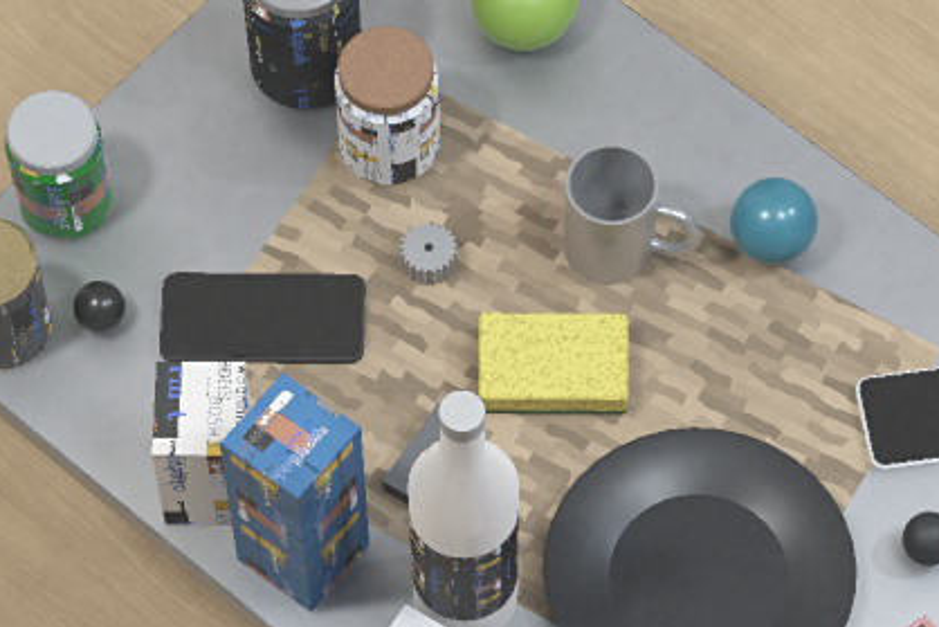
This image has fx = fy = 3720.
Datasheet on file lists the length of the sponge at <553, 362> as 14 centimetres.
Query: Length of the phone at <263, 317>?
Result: 19 centimetres.
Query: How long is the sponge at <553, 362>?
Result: 14 centimetres.
